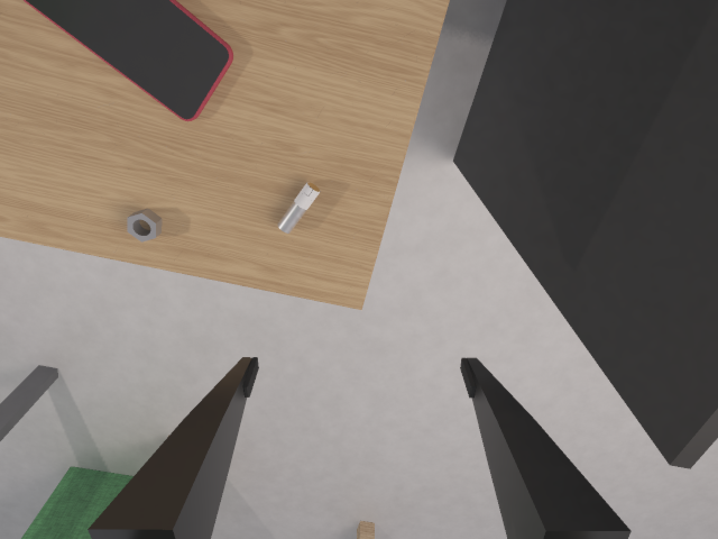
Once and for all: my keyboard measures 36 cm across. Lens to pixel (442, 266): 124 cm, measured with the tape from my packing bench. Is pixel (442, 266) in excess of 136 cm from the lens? No.
